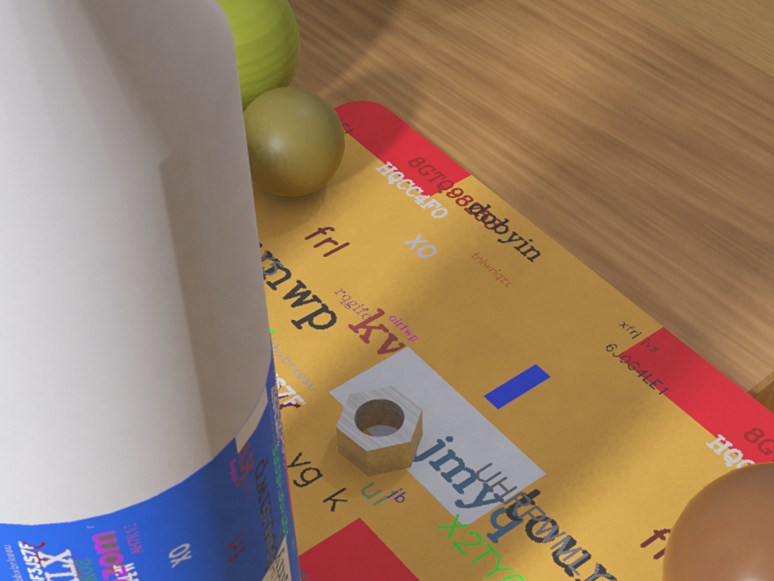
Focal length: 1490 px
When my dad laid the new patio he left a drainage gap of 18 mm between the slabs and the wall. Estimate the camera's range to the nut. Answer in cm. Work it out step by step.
Actual span ≈ 2.9 cm
Opposite edges: (337, 439), (422, 422)
Apparent span = sqrt((422 - 337)^2 + (439 - 422)^2) = 87 px
Distance from the camera = focal length * actual span / apparent span = 1490 * 2.9 / 87 = 49.7 cm
